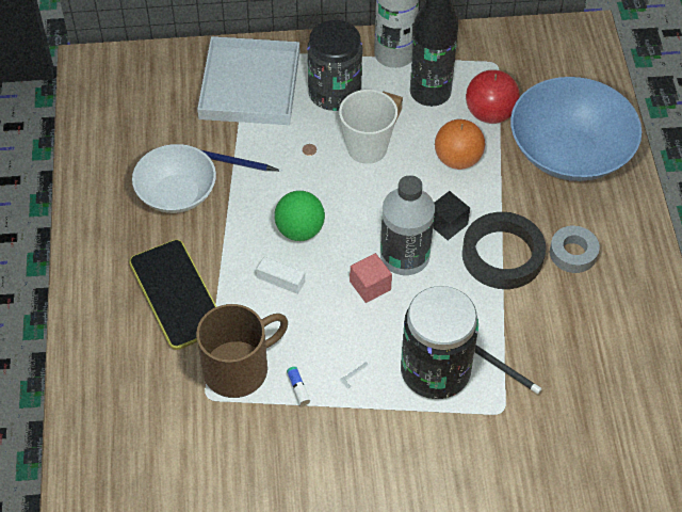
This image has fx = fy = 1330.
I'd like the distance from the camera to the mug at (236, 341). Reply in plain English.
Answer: The camera depth at the mug at (236, 341) is 5.5 feet.
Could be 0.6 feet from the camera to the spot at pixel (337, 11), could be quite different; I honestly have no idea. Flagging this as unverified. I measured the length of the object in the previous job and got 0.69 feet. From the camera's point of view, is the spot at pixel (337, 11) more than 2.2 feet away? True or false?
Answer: true
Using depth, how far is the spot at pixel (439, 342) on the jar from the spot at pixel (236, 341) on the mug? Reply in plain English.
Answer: The 3D distance between the spot at pixel (439, 342) on the jar and the spot at pixel (236, 341) on the mug comes to 0.9 feet.
